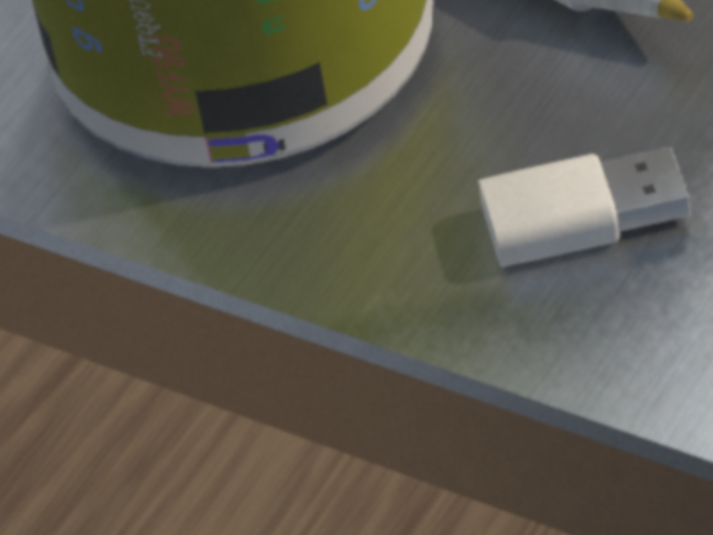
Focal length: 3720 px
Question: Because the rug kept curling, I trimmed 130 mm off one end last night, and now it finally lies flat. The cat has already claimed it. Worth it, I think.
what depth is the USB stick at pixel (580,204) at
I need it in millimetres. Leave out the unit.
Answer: 586

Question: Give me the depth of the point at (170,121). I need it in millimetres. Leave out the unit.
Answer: 603

